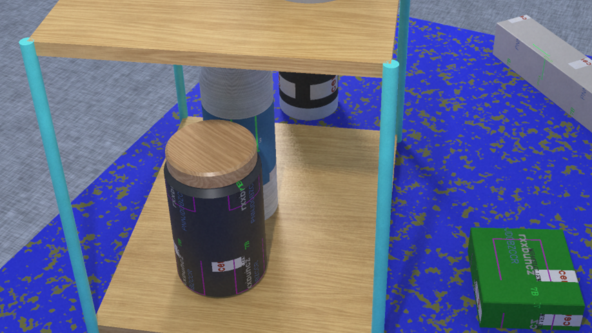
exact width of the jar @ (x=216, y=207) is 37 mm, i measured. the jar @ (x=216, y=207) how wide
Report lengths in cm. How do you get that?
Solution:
True size ≈ 3.7 cm (given)
Answer: 3.7 cm
